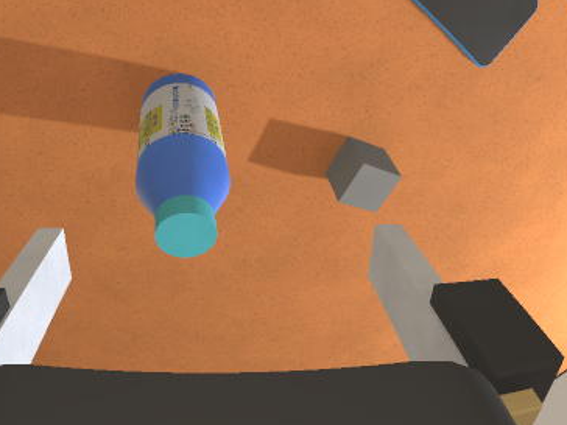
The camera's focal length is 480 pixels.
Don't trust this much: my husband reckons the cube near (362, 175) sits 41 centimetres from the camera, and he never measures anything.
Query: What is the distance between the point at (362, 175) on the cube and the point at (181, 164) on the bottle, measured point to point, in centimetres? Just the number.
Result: 15.6
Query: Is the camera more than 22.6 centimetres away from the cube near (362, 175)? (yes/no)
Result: Yes.
